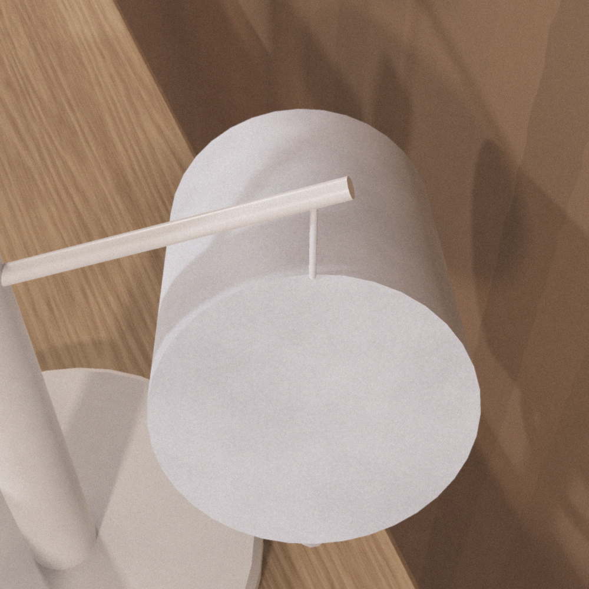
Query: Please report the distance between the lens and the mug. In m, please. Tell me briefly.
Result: Estimated at 0.31 m.
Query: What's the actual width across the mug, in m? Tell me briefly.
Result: 0.085 m or so.
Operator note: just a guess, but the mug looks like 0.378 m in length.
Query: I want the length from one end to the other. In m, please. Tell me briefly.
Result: Maybe 0.133 m.
